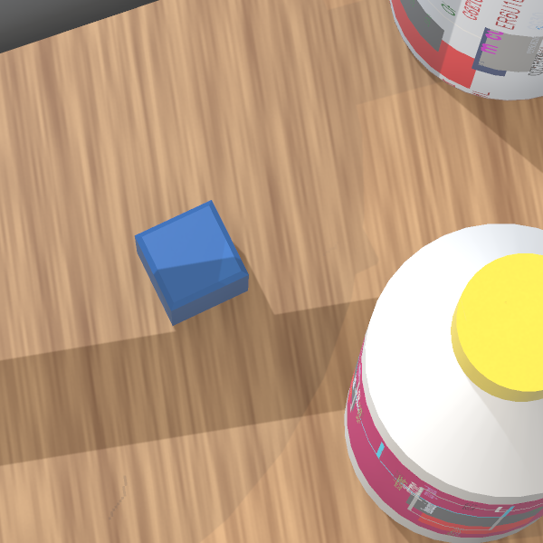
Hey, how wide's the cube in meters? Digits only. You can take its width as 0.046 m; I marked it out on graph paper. 0.046
